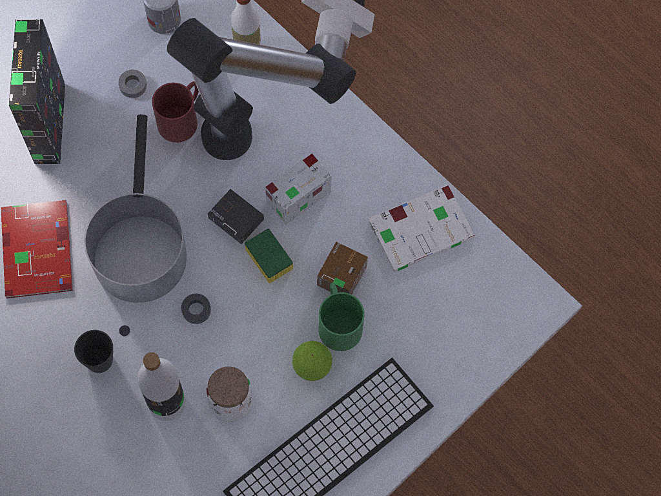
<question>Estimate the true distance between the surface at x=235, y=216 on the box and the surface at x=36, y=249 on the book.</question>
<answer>1.4 ft</answer>
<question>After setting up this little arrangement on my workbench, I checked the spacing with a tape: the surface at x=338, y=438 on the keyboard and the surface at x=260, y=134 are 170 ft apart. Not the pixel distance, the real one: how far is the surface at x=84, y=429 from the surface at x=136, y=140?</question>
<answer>2 ft</answer>
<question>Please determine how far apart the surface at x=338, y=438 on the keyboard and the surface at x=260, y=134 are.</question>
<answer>That 170 ft doesn't fit this picture. I'd estimate 2.3 ft.</answer>
